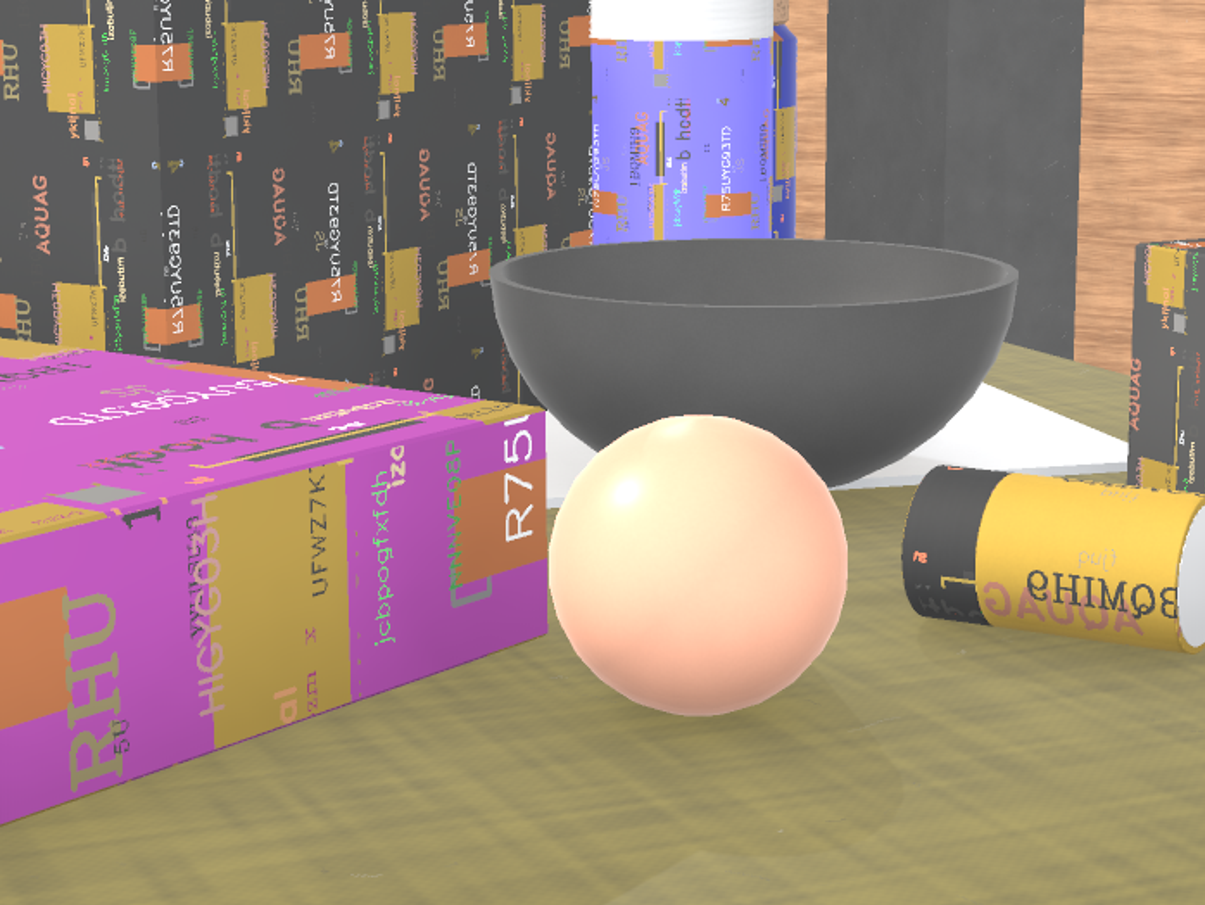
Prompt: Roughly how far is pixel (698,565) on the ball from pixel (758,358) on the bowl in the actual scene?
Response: 177 mm

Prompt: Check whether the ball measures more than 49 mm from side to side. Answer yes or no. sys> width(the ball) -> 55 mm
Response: yes

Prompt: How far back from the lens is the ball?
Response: 504 mm

